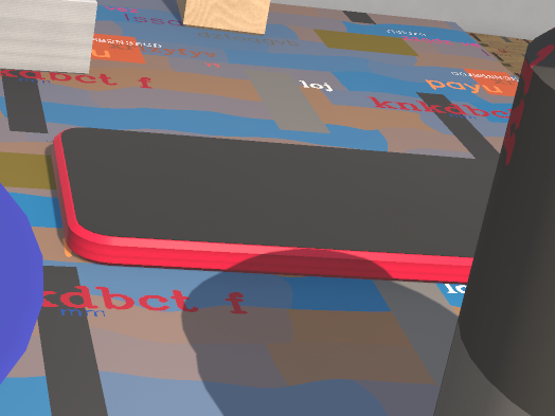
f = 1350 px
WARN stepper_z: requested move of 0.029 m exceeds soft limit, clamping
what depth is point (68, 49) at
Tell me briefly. Roughly 0.463 m.
